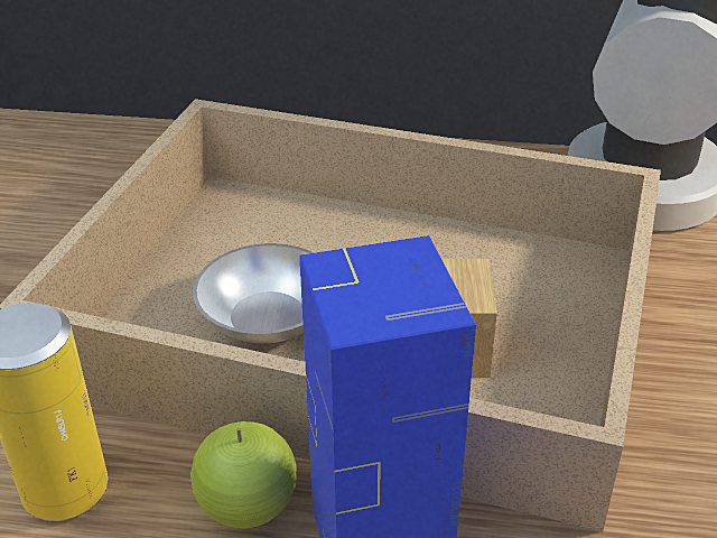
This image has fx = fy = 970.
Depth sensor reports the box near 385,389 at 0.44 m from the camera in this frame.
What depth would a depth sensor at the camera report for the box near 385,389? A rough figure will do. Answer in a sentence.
The camera is 0.44 m from the box near 385,389.
